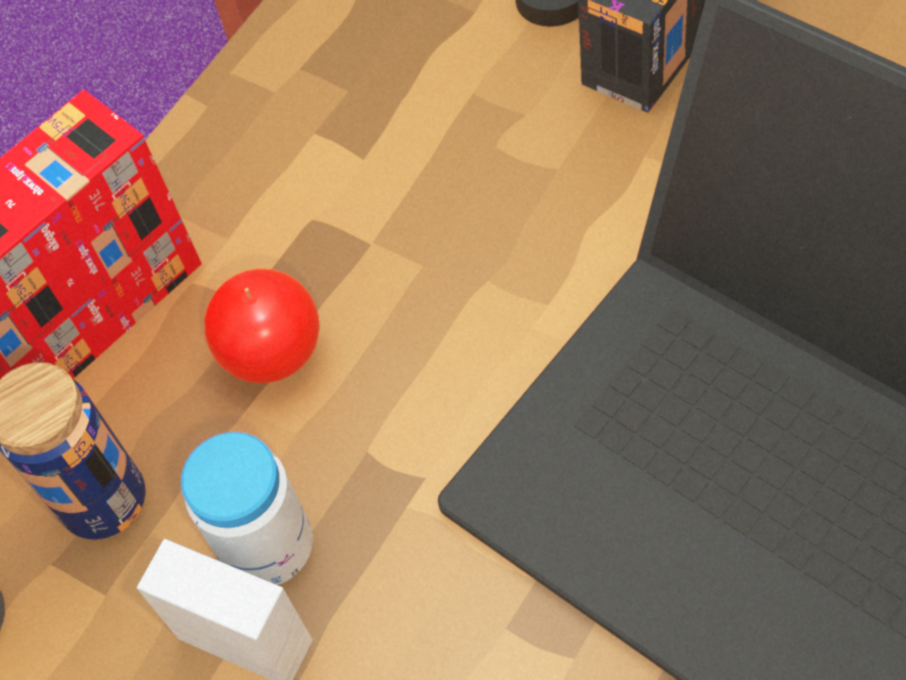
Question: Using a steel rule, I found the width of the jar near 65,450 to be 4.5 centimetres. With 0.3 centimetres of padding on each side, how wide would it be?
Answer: Going by the figure you gave, it's 5.1 centimetres.

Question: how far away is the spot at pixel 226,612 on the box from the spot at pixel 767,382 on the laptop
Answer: I get 28.8 centimetres.

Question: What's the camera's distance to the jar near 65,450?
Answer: It's 63.8 centimetres away.

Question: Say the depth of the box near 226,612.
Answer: It's 61.1 centimetres away.

